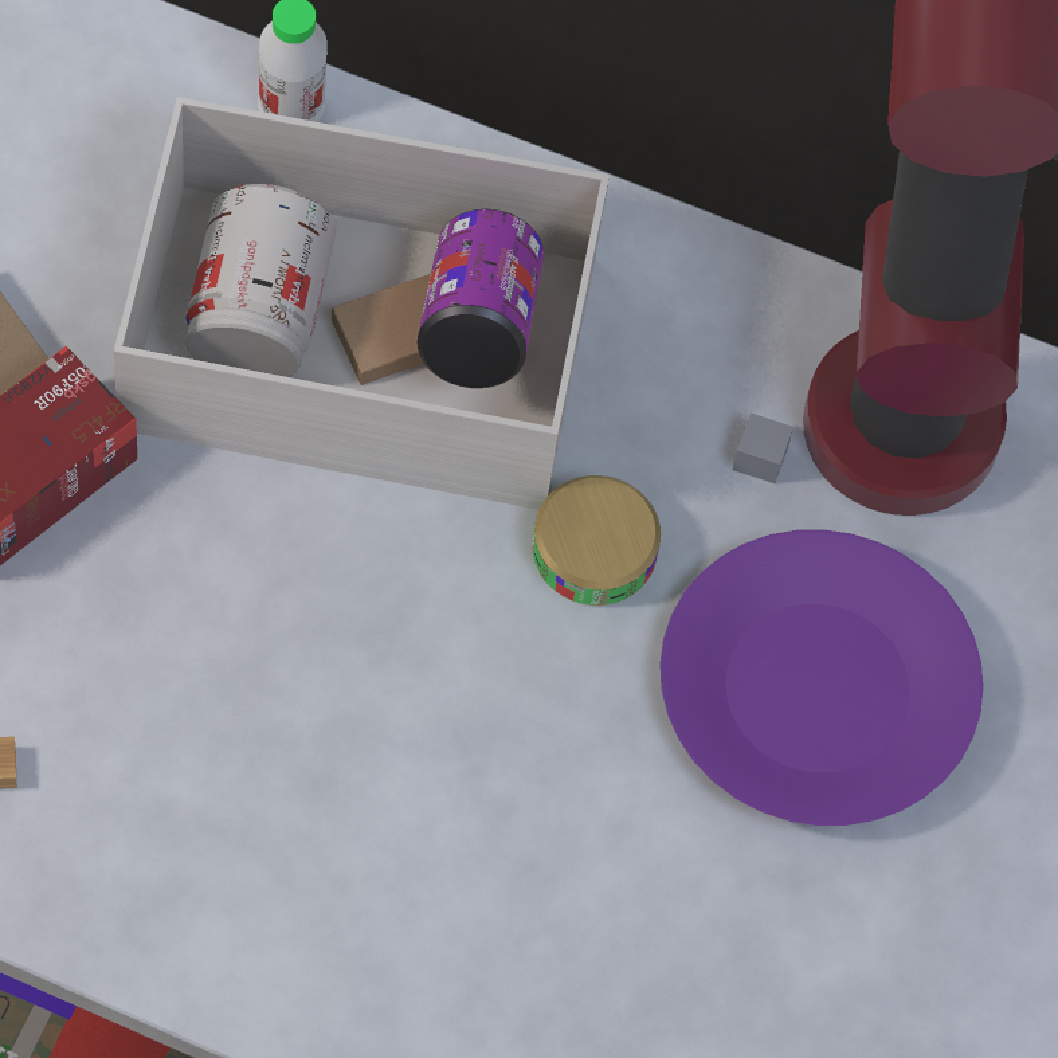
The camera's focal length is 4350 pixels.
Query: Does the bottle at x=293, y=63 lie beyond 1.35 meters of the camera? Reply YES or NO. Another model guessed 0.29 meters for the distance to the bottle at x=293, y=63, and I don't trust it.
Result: YES
